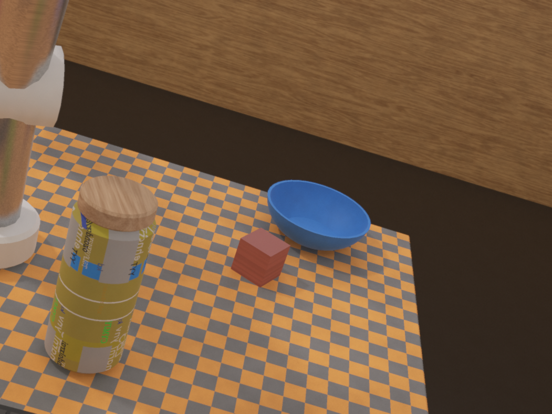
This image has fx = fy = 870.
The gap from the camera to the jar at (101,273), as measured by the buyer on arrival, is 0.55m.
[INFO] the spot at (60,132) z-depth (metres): 0.894
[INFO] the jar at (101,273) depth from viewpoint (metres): 0.55
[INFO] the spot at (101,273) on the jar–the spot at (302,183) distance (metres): 0.369
